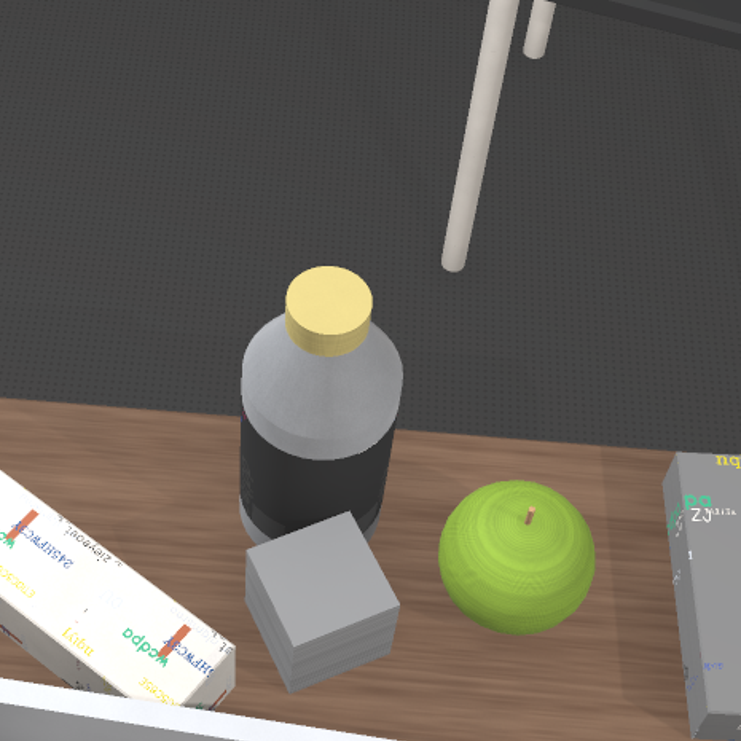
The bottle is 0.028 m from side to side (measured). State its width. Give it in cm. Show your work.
Physical span: about 2.8 cm (as stated)
So the width is 2.8 cm.
